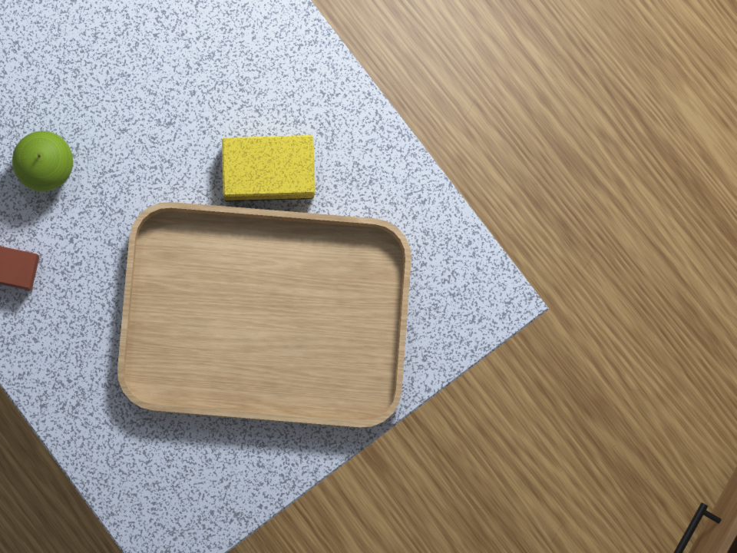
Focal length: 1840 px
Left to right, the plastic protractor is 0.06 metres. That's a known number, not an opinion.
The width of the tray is 0.3 metres.
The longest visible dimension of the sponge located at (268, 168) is 0.1 metres.
